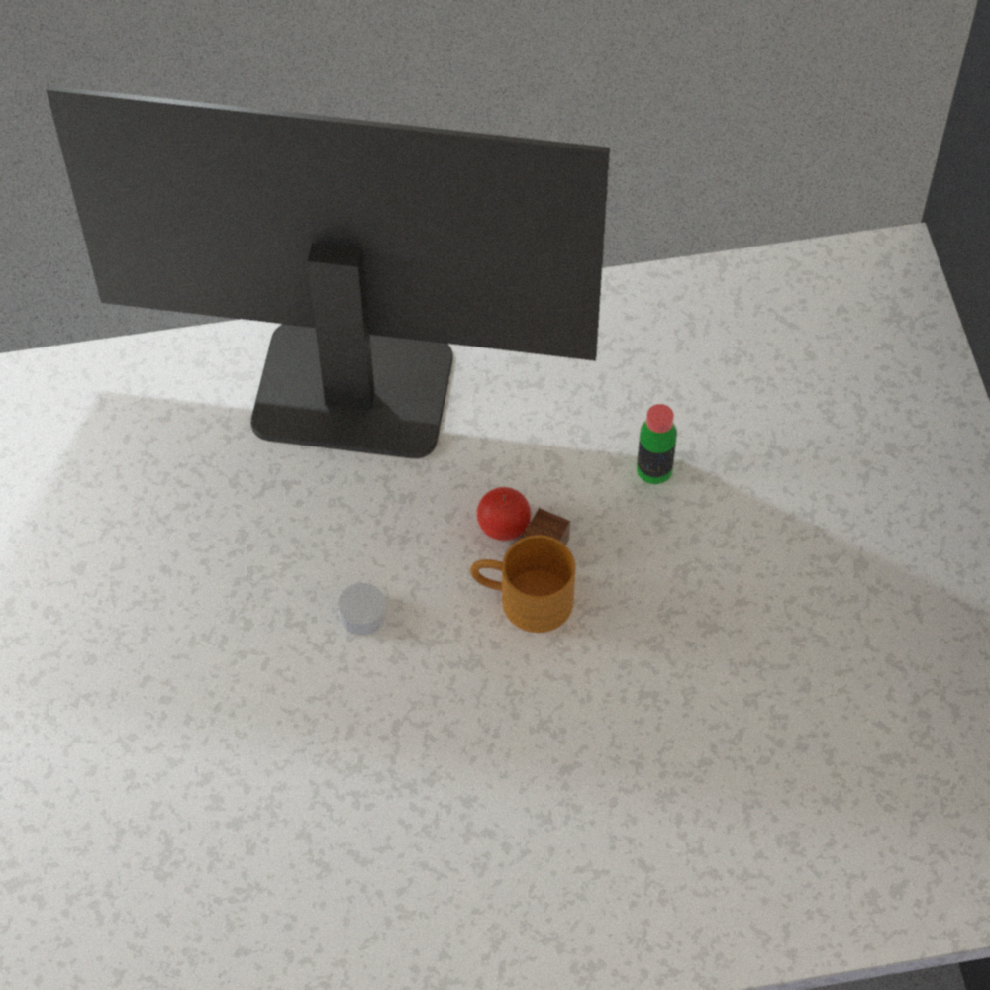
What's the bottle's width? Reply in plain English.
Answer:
roughly 0.04 metres
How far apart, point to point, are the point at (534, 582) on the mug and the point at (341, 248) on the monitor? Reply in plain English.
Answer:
roughly 0.43 metres
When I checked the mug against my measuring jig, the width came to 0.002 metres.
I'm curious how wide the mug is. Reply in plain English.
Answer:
I think there's been a mix-up: it looks like 0.09 metres, not 0.002 metres.
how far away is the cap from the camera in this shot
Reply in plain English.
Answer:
2.37 metres.
